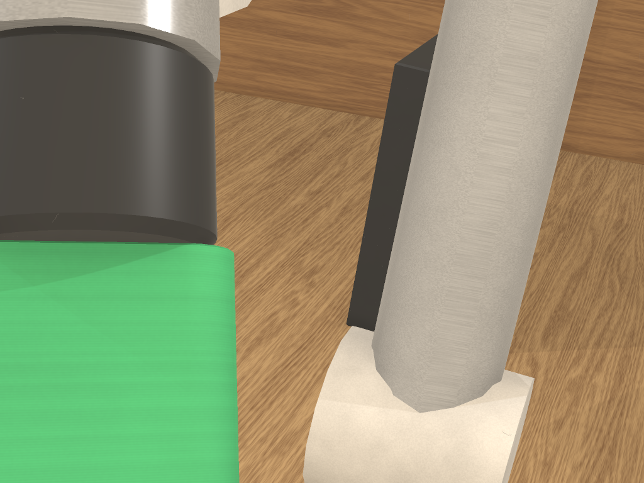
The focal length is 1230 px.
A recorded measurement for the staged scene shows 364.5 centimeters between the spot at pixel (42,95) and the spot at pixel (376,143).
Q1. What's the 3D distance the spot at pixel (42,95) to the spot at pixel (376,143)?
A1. 364.5 centimeters.

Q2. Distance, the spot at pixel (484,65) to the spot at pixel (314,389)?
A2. 189 centimeters.

